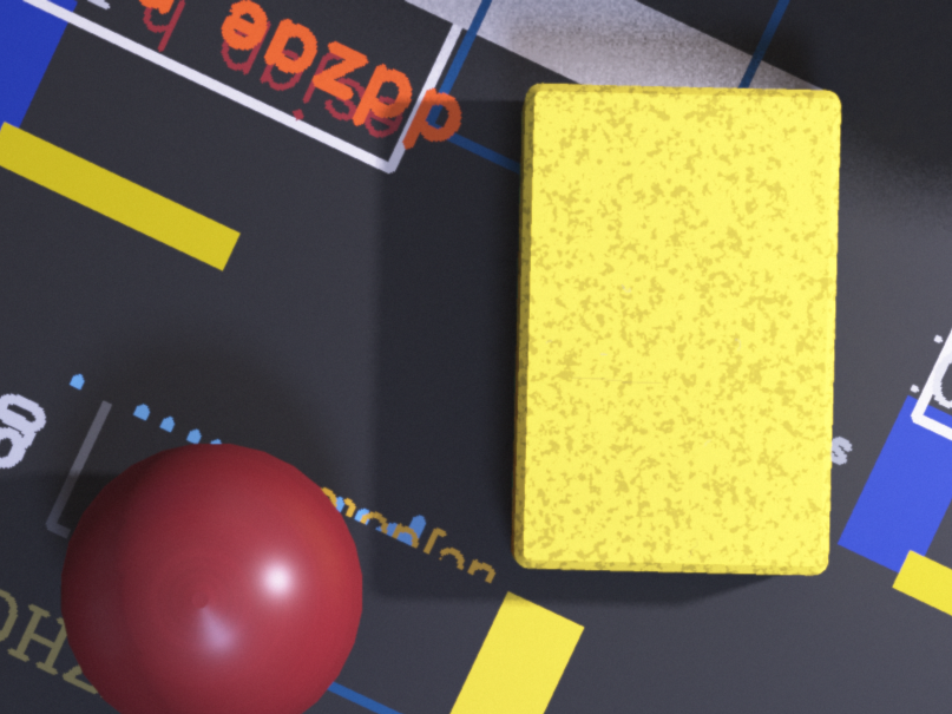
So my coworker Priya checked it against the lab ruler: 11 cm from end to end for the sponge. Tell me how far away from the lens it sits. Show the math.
Actual span = 11.0 cm (from the question)
Opposite edges: (669, 570), (681, 88)
Span in pixels = sqrt((681 - 669)**2 + (570 - 88)**2) = 482 px
Focal length ~ 2680 px
Depth = focal length * actual span / span in pixels = 2680 * 11.0 / 482 = 61.2 cm
